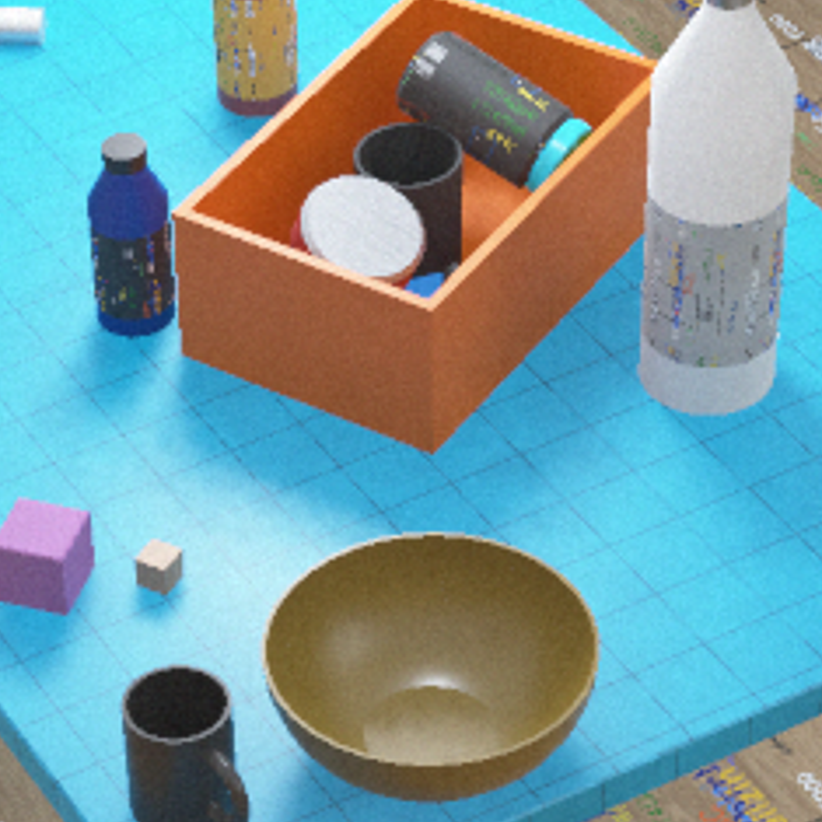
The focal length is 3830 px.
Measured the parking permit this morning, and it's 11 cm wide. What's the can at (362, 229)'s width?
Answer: 8 cm
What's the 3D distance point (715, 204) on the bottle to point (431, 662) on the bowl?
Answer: 34 cm
